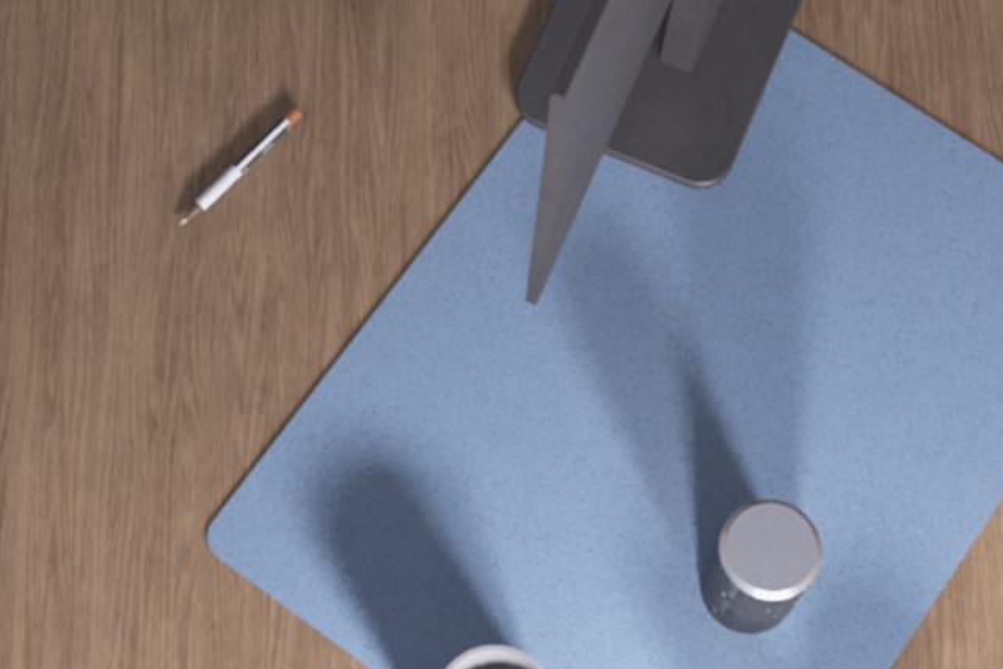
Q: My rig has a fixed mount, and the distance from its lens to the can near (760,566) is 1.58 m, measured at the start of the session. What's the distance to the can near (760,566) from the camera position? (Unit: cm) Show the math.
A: Distance = 158.0 cm (as stated)
No estimate is needed, so the answer is 158.0 cm.
